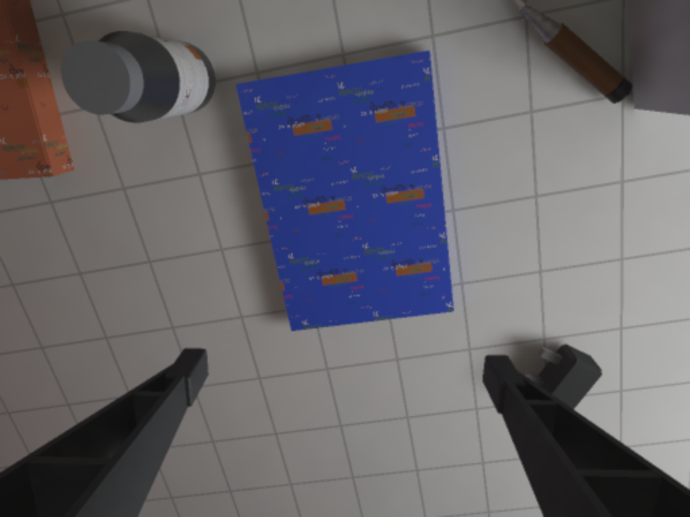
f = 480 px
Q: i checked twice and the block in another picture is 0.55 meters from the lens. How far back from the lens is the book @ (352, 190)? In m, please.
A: 0.312 meters
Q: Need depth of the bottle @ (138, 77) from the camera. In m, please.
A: 0.214 meters
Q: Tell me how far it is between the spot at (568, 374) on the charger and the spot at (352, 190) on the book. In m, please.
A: 0.197 meters
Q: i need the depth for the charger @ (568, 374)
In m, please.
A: 0.337 meters
